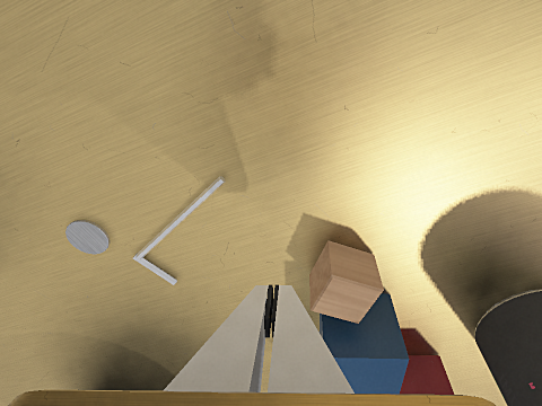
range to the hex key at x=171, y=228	19 centimeters.
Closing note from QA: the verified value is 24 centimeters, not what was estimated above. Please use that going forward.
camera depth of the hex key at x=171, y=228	24 centimeters.
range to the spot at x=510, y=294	26 centimeters.
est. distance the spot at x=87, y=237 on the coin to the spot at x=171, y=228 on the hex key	7 centimeters.
